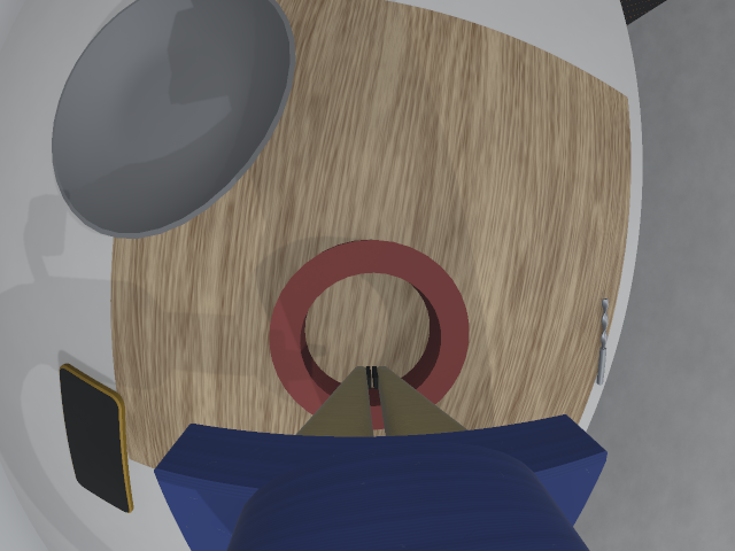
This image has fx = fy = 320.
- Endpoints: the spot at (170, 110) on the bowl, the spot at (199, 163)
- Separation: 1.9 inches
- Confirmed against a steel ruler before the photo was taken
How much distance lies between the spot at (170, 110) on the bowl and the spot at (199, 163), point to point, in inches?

1.9 inches.

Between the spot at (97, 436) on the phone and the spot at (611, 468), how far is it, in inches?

Around 29.6 inches.

